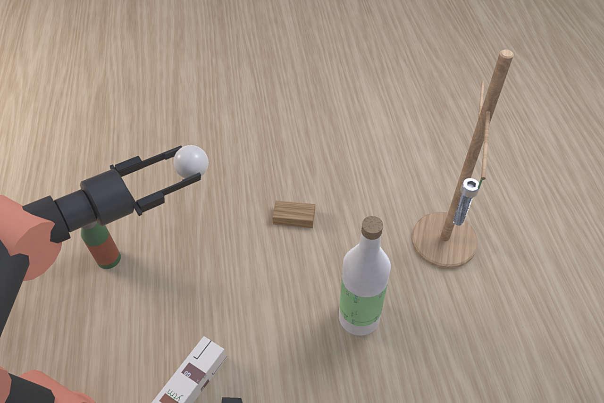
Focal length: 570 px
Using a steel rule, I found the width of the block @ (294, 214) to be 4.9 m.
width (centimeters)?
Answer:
Roughly 4.9 cm. The 4.9 m figure must have the wrong number or unit.
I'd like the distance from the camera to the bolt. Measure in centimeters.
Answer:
around 83.1 cm
